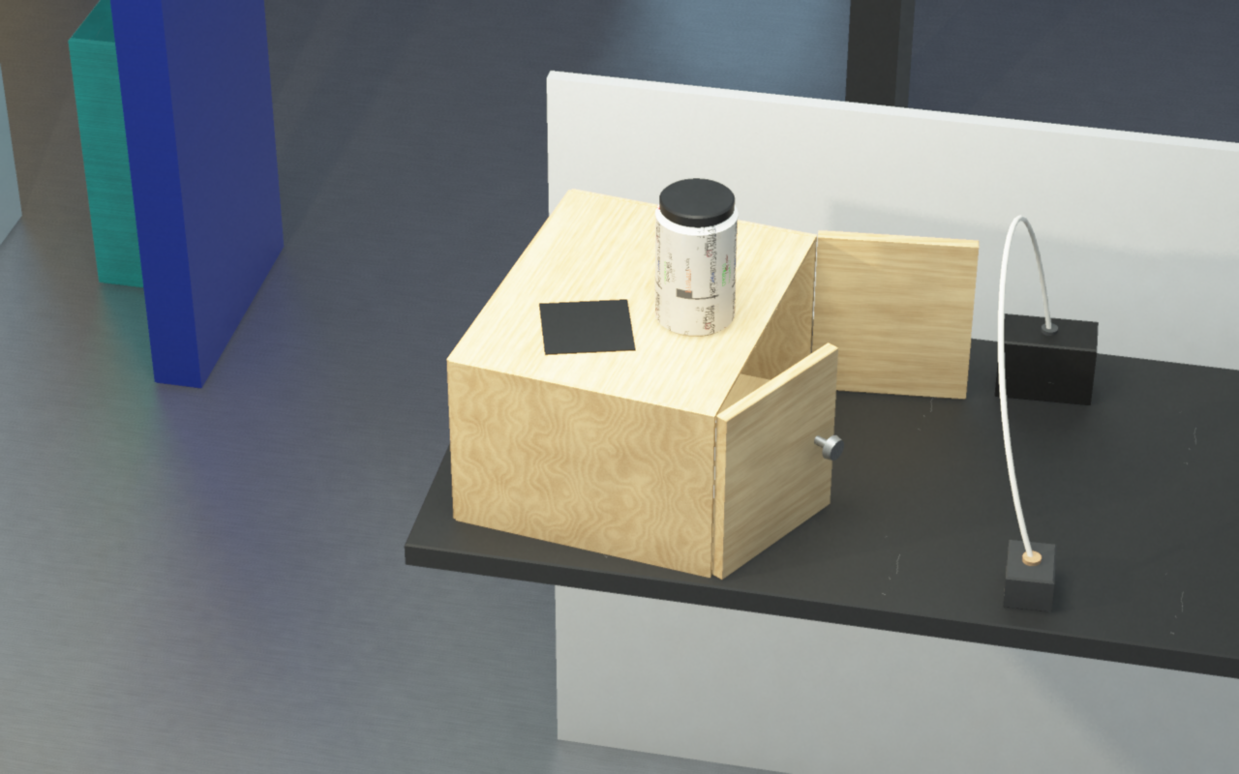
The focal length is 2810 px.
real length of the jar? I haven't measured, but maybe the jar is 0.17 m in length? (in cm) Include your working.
Distance ≈ 296.3 cm
Endpoints: (695, 336), (696, 178)
Size in the image = √((696 − 695)² + (336 − 178)²) = 158 px
Physical size = distance × size in the image ÷ focal length = 296.3 × 158 ÷ 2810 = 16.7 cm
